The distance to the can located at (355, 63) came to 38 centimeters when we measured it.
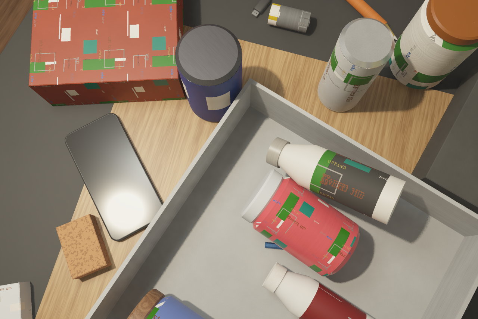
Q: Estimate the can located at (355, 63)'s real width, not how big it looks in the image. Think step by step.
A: Depth = 38.0 cm (from the question)
Opposite edges: (333, 49), (374, 79)
Apparent size = √((374 - 333)² + (79 - 49)²) = 51 px
Focal length ≈ 450 px
True size = depth × apparent size / focal length = 38.0 × 51 / 450 = 4.3 cm
